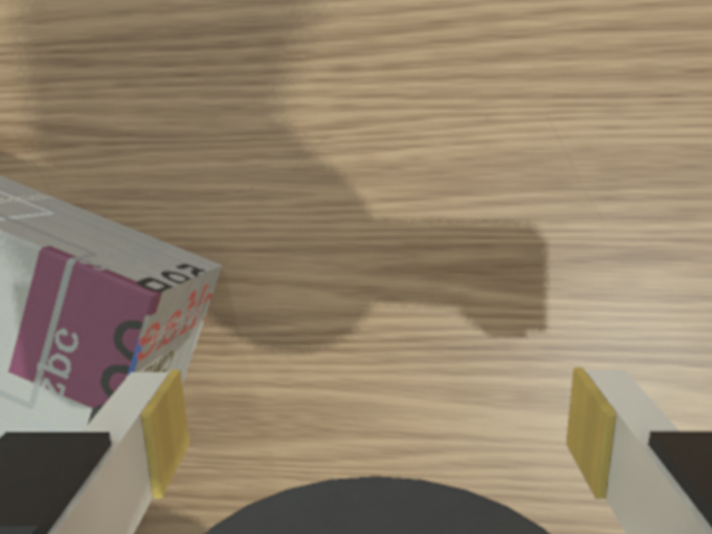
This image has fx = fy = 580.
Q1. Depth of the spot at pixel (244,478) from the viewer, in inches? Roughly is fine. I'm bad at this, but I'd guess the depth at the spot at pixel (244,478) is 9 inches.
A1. 7 inches

